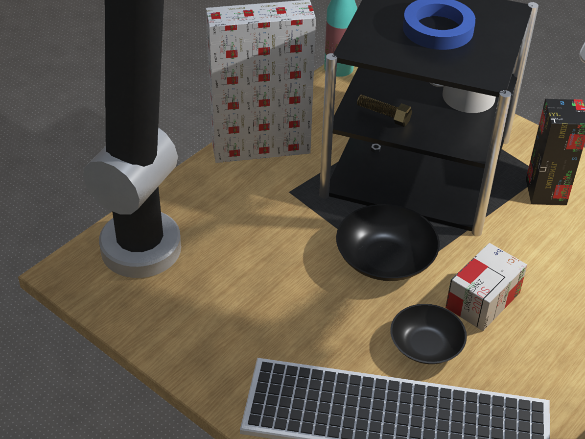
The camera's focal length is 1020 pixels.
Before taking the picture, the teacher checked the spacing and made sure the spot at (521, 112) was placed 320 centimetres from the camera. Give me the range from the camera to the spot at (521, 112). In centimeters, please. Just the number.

320

